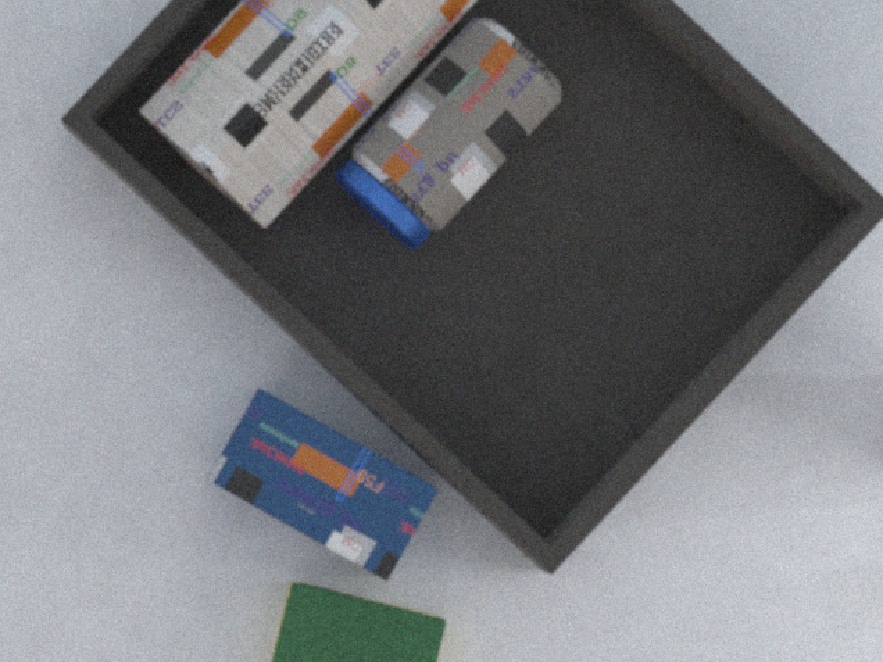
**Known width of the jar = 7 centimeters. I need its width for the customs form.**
7 centimeters

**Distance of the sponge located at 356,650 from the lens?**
283 centimeters

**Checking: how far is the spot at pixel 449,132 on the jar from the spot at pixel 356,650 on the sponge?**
31 centimeters

